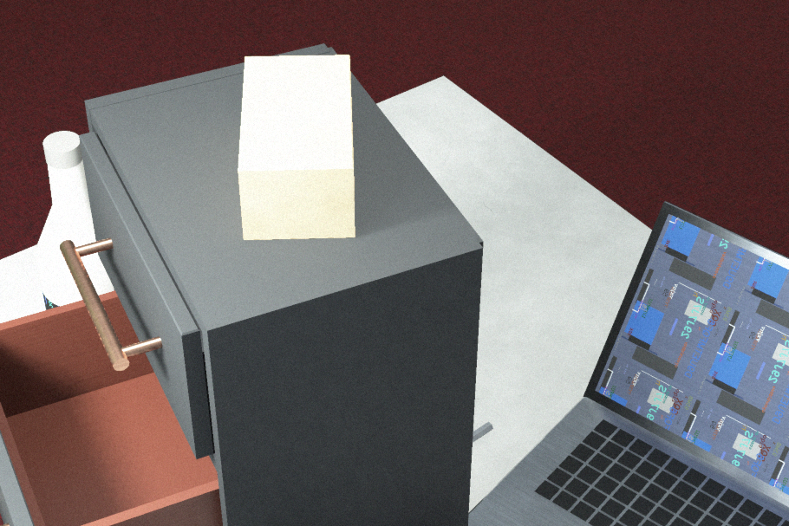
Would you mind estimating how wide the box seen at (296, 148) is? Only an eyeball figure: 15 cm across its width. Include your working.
Depth ~ 96.3 cm
Edges: (240, 148), (352, 146)
Apparent size = sqrt((352 - 240)**2 + (148 - 146)**2) = 112 px
Focal length ~ 1510 px
Real size = depth * apparent size / focal length = 96.3 * 112 / 1510 = 7.1 cm
